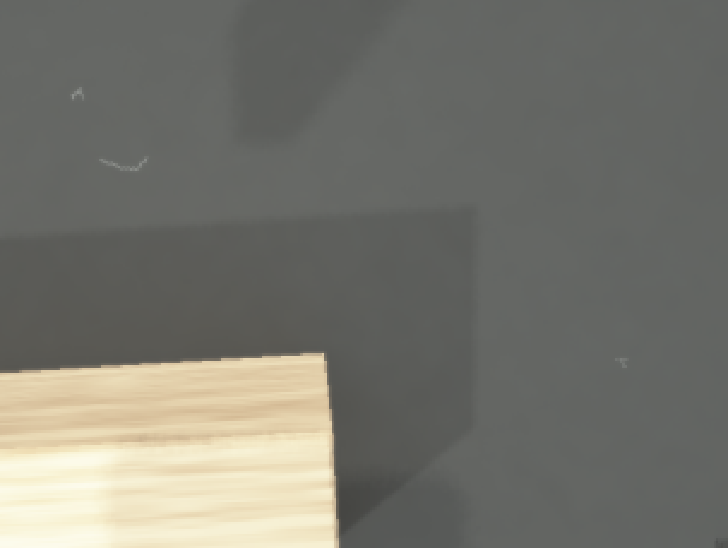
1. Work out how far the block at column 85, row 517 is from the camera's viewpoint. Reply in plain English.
In camera coordinates, the block at column 85, row 517 has a depth of 10.1 cm.
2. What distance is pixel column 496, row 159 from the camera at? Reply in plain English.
In camera coordinates, pixel column 496, row 159 has a depth of 12.7 cm.
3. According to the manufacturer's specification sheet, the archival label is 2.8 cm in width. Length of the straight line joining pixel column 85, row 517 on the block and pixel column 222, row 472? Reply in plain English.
In the real scene, pixel column 85, row 517 on the block and pixel column 222, row 472 are separated by 2.2 cm, point to point.
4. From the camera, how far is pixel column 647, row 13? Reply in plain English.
The depth of pixel column 647, row 13 is 12.4 cm.
